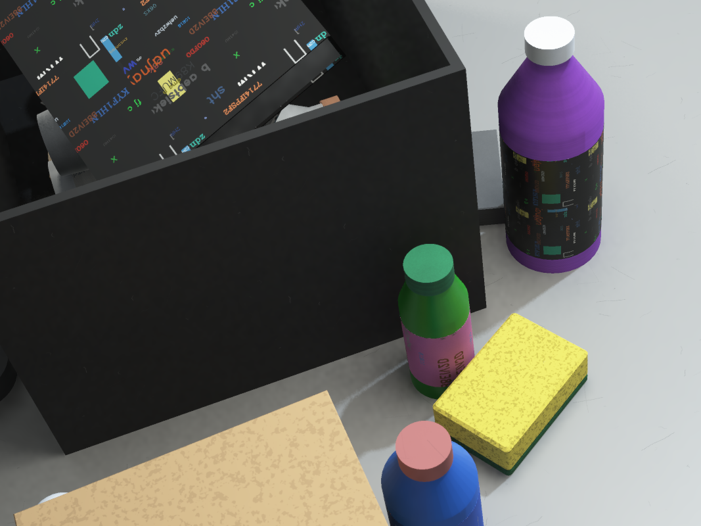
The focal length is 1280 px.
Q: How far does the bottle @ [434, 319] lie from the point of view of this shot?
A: 771 mm
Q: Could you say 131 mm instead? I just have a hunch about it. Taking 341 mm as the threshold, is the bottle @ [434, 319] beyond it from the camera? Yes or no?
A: yes
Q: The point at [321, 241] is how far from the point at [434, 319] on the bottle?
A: 83 mm
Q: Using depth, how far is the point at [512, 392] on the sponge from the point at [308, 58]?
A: 241 mm
